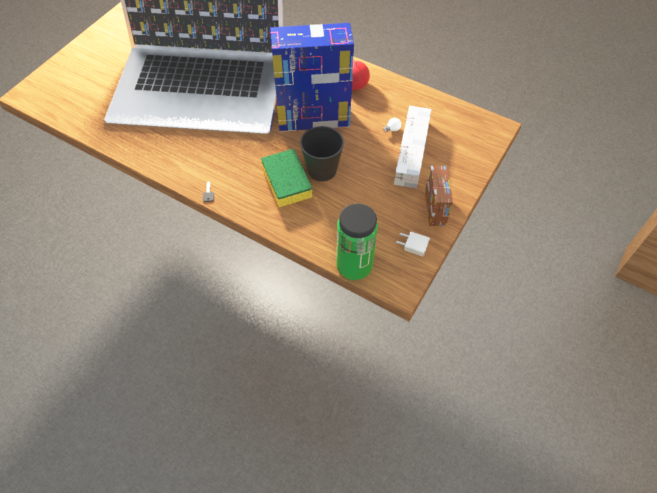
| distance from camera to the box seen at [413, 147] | 118 centimeters |
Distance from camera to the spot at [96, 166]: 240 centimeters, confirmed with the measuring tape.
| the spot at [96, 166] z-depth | 240 centimeters |
